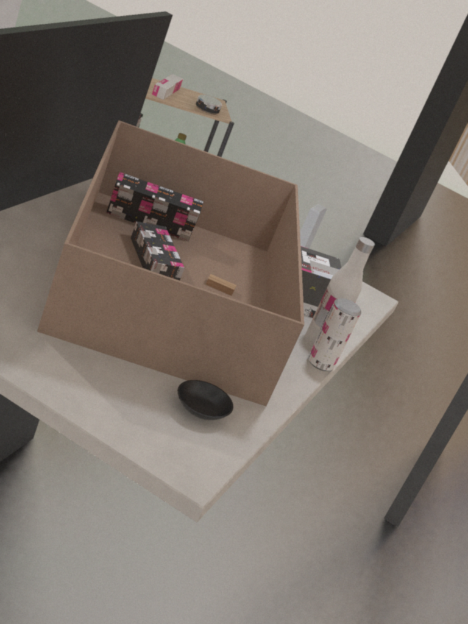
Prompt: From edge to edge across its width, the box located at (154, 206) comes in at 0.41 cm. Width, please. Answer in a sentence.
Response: It looks closer to 8 cm, so I'd double-check that 0.41 cm.

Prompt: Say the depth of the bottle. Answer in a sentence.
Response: The bottle sits about 183 cm away.

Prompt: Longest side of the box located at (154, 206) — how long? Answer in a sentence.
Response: It's 18 cm long.

